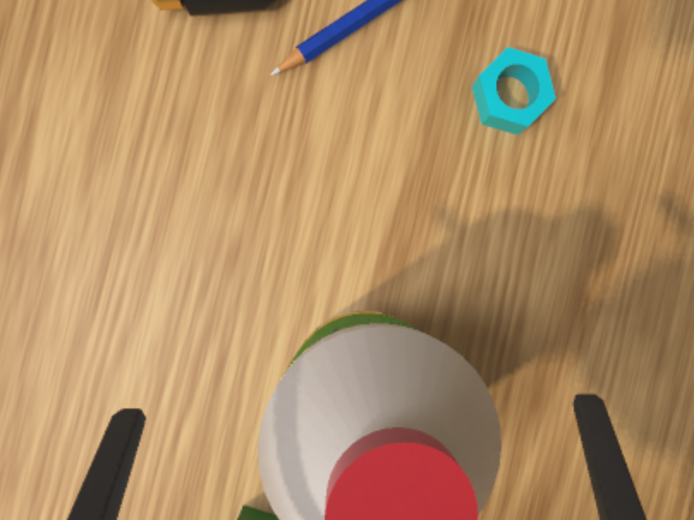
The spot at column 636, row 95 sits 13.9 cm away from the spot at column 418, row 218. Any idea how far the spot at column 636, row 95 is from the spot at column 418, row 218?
13.9 cm
